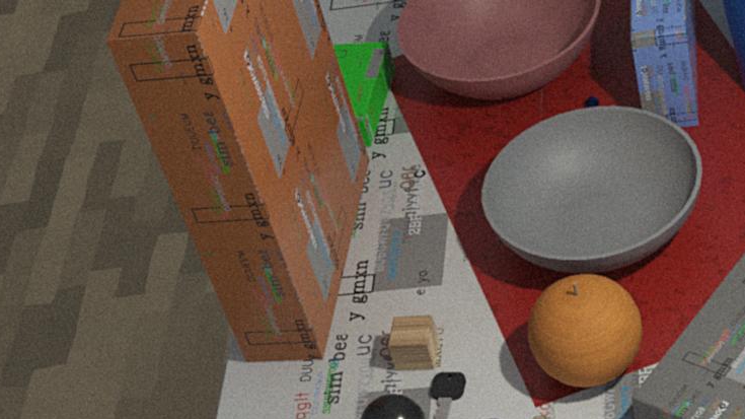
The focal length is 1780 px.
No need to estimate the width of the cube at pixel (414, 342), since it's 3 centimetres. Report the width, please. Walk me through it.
Physical size ≈ 3.0 cm (from the question)
No estimate is needed, so the answer is 3.0 cm.
